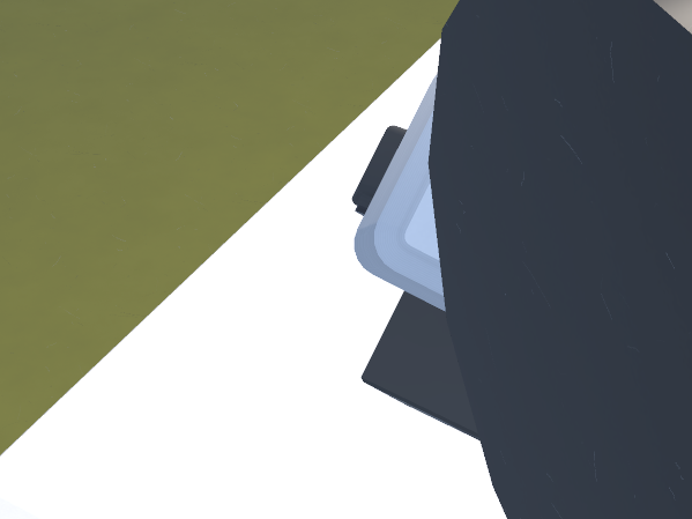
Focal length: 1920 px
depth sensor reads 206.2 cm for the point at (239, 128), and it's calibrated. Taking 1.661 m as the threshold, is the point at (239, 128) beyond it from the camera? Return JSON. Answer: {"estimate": true}
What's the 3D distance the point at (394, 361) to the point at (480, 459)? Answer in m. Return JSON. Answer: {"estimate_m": 0.14}
